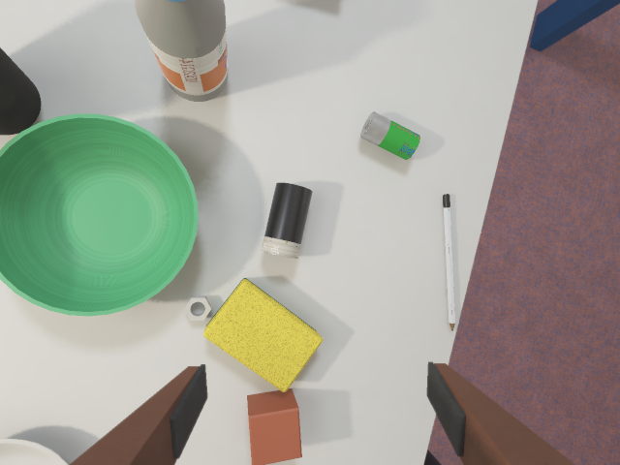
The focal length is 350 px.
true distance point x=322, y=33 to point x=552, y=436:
170.6 centimetres
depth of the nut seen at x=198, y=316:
30.2 centimetres
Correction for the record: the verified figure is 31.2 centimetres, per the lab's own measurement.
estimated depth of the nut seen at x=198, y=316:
31.2 centimetres
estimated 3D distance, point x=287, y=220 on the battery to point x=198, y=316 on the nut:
11.5 centimetres
